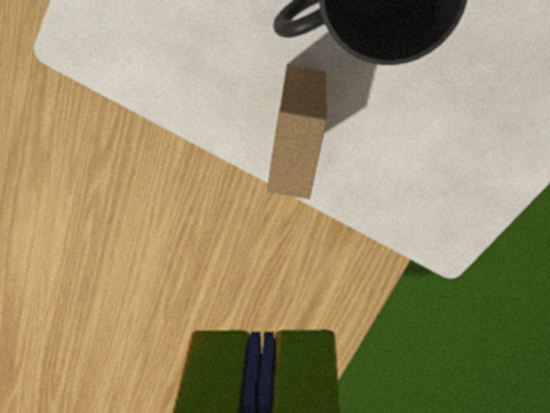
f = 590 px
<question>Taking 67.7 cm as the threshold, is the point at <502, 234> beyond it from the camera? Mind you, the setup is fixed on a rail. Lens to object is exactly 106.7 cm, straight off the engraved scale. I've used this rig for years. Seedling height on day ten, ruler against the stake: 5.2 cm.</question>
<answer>Yes</answer>
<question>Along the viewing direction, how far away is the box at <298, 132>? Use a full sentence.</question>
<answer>Relative to the camera, the box at <298, 132> sits at a depth of 30.1 cm.</answer>
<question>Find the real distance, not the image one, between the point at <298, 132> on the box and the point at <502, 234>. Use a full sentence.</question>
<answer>Between the point at <298, 132> on the box and the point at <502, 234>, the distance is 87.3 cm.</answer>
